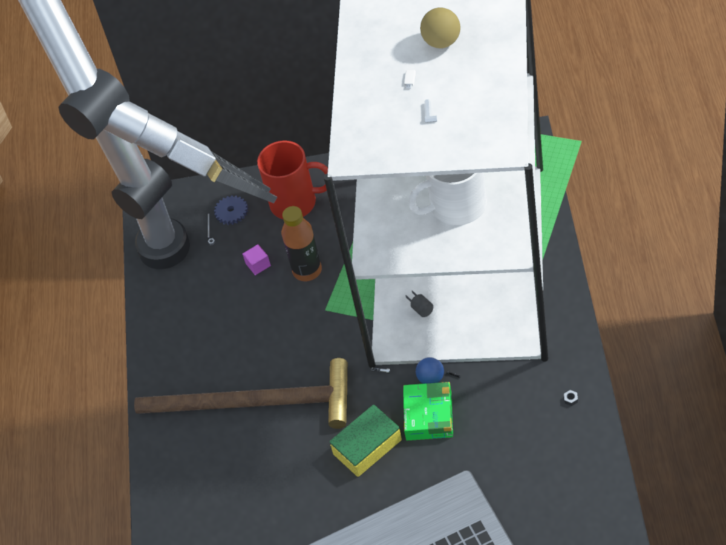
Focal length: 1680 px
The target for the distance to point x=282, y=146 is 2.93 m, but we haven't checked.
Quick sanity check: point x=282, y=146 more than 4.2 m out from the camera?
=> no
